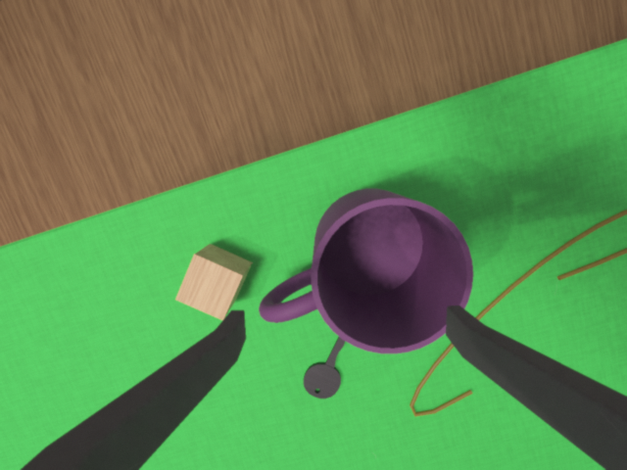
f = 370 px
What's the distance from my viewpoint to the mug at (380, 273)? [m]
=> About 0.254 m
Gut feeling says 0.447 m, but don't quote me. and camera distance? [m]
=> About 0.254 m
